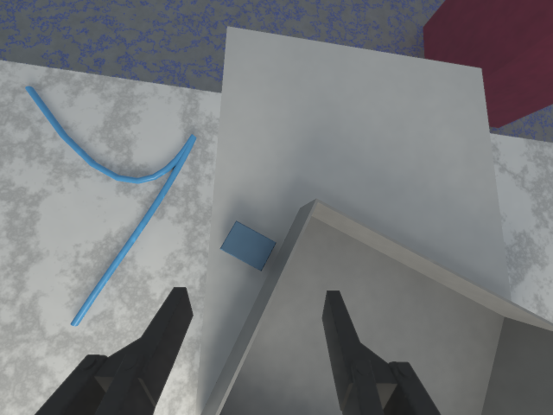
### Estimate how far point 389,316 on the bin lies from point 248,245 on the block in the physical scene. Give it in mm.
192

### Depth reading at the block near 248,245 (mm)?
227

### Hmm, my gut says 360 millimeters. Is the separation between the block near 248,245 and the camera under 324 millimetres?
yes

